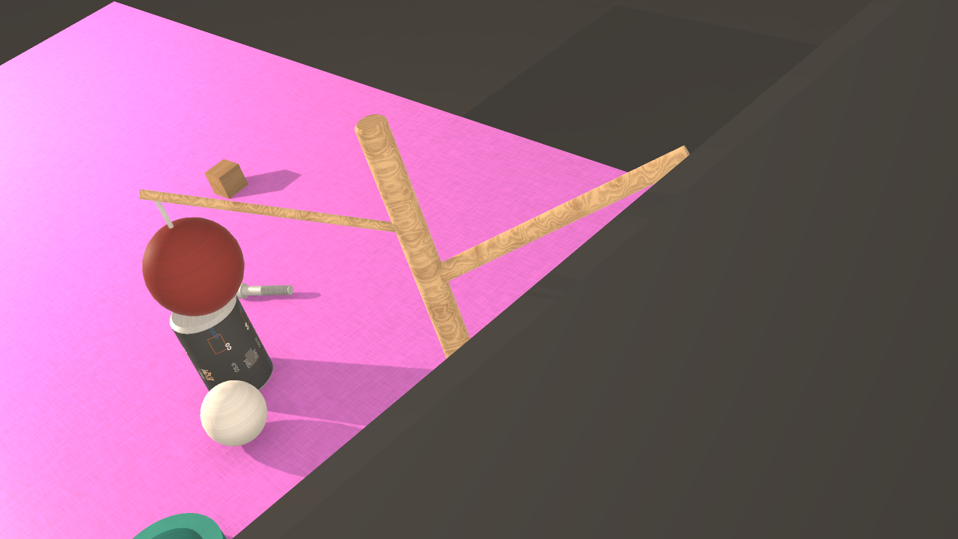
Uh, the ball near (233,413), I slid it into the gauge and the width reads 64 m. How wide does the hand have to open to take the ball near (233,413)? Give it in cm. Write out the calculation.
64 m can't be right, so I'll go by the picture.
Depth ~ 113.2 cm
Endpoints: (200, 413), (266, 413)
Size in the image = 266 - 200 = 66 px
Focal length ~ 1130 px
Physical size = depth * size in the image / focal length = 113.2 * 66 / 1130 = 6.6 cm
